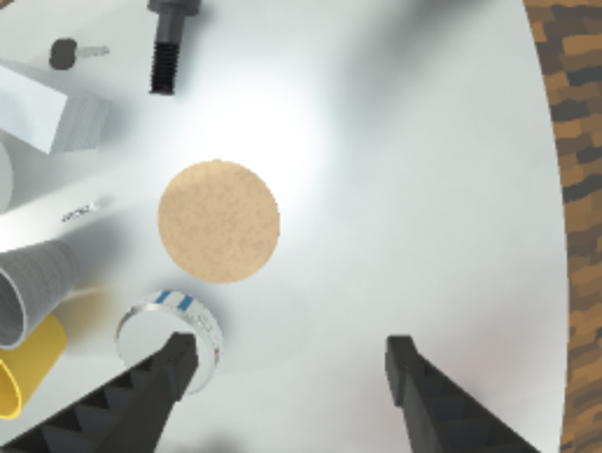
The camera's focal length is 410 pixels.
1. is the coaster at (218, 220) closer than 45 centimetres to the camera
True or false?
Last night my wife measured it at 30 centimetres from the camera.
True
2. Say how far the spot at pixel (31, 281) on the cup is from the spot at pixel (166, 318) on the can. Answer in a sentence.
I get 10.5 centimetres.
